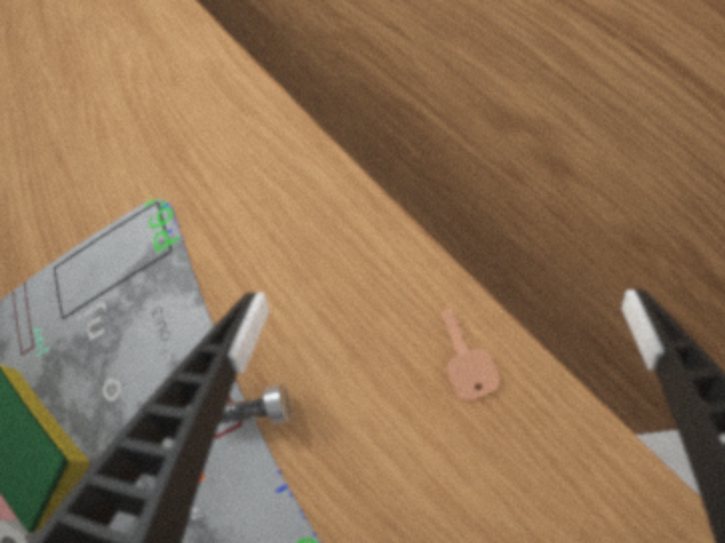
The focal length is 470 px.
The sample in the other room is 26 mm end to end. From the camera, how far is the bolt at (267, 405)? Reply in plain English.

Estimated at 210 mm.

